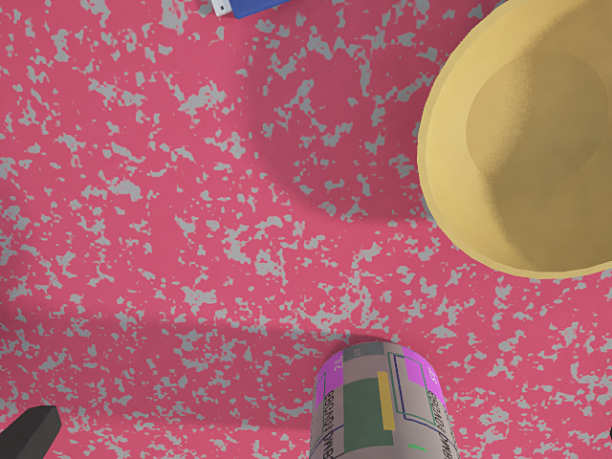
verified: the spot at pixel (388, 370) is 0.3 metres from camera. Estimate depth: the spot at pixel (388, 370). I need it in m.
0.3 metres.
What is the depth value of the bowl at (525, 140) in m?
0.269 metres.
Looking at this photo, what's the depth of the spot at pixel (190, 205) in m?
0.304 metres.
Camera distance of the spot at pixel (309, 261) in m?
0.314 metres.
